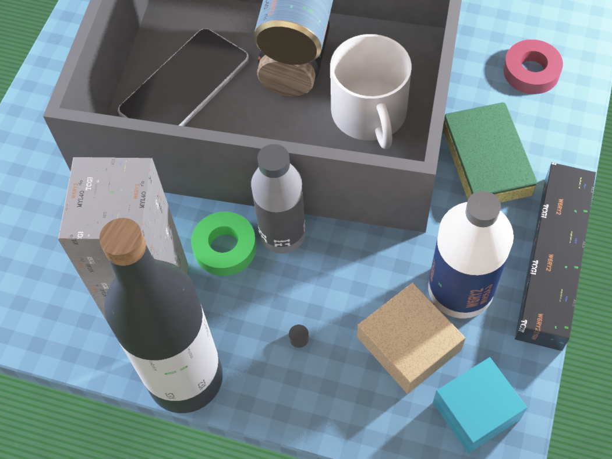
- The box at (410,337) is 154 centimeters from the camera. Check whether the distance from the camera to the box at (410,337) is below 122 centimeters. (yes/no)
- no
